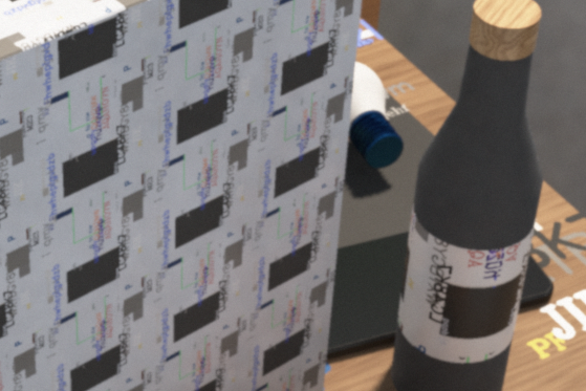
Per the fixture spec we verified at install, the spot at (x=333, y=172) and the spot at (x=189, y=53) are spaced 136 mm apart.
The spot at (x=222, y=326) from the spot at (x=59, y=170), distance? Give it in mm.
162 mm
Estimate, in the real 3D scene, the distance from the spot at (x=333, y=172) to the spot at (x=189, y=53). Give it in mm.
136 mm
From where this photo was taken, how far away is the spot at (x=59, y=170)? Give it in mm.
670 mm
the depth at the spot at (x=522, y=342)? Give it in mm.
938 mm
